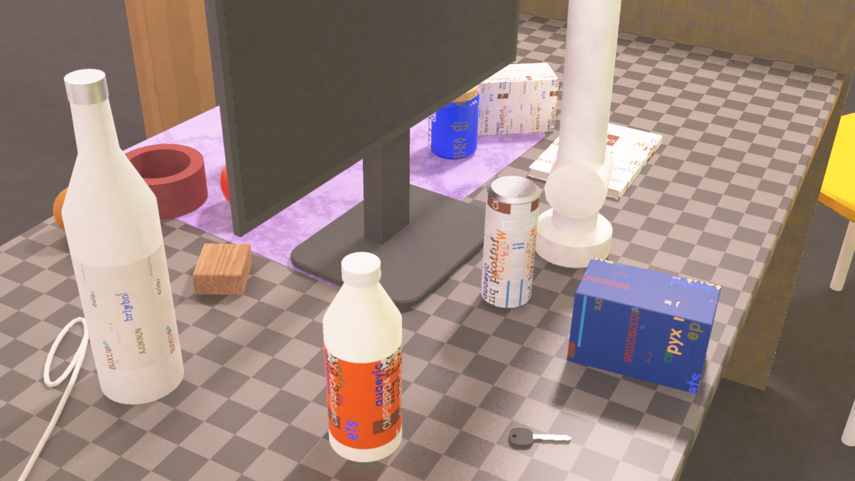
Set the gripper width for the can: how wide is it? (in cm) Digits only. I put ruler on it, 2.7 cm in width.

2.7

